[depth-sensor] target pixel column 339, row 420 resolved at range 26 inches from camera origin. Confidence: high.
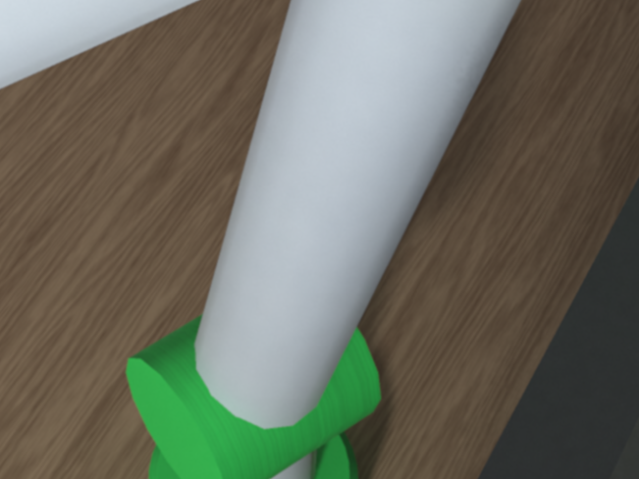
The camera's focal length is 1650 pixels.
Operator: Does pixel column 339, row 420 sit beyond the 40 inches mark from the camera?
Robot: No.
